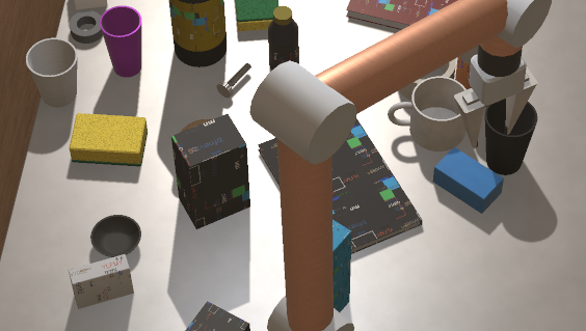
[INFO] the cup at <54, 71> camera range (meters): 2.53
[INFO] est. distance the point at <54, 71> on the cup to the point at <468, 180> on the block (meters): 0.7
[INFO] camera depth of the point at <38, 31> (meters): 3.06
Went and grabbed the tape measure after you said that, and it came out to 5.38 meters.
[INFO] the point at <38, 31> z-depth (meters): 5.38
